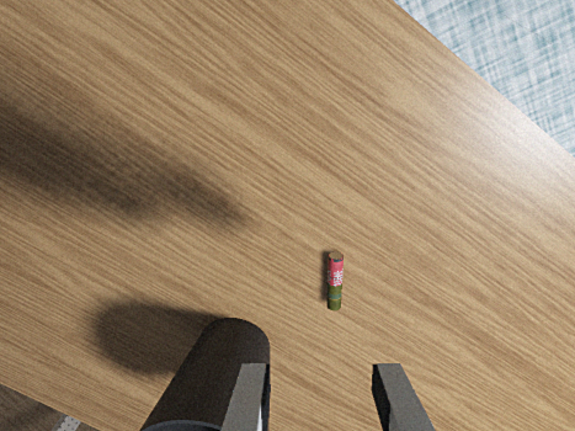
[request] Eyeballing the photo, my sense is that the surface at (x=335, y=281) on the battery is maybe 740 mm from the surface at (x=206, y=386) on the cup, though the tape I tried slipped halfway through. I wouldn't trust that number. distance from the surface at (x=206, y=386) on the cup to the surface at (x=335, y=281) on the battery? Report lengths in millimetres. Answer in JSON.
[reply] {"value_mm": 104}
